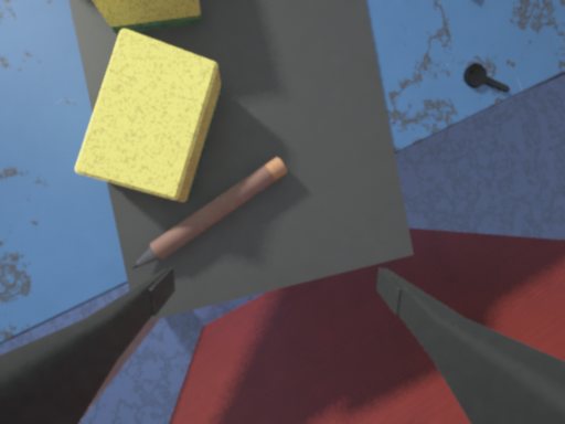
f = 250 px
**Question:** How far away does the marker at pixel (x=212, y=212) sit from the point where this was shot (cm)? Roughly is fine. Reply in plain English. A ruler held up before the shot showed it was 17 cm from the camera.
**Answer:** The depth of the marker at pixel (x=212, y=212) is 17 cm.

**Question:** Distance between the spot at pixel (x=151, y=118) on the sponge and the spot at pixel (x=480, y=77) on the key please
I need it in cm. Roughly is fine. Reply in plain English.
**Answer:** A straight line from the spot at pixel (x=151, y=118) on the sponge to the spot at pixel (x=480, y=77) on the key would be 27 cm long.

